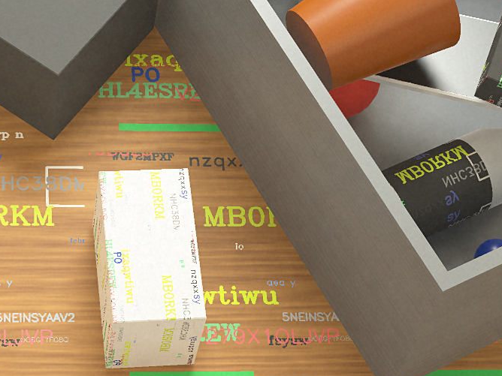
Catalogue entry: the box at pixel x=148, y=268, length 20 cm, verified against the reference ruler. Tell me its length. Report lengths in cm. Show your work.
Real size: about 20.0 cm, as given
No estimate is needed, so the answer is 20.0 cm.
